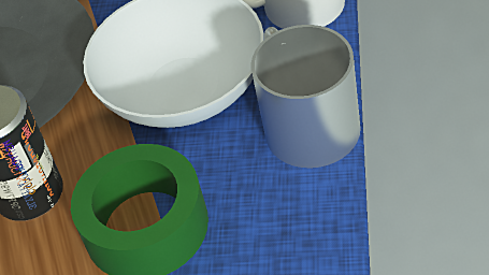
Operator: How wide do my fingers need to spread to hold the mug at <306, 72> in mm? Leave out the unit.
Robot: 87
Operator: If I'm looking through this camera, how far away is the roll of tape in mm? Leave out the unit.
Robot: 897
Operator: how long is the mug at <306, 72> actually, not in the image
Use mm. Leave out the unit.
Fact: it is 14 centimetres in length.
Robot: 140
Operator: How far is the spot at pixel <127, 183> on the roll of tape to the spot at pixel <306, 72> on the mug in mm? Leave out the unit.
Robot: 215
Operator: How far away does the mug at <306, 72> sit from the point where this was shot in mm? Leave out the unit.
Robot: 1016
